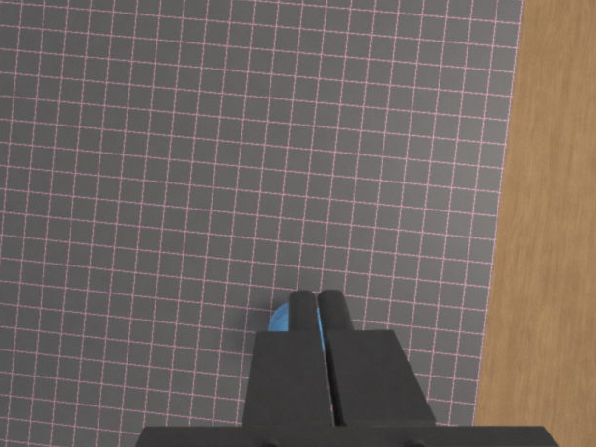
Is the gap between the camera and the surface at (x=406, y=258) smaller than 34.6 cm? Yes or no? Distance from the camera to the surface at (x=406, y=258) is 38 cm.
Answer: No.
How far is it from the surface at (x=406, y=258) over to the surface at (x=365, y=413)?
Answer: 30.2 cm.
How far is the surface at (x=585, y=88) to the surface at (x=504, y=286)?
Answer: 82.3 cm.
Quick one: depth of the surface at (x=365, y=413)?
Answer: 9.8 cm.
